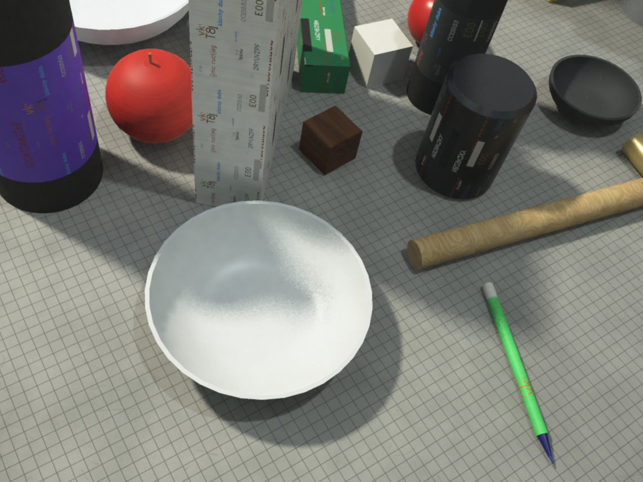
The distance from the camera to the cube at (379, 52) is 65 centimeters.
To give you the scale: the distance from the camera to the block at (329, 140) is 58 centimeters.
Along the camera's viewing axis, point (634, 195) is 61 centimeters out.
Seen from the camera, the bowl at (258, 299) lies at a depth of 52 centimeters.
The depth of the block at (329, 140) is 58 centimeters.
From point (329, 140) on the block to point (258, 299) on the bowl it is 15 centimeters.
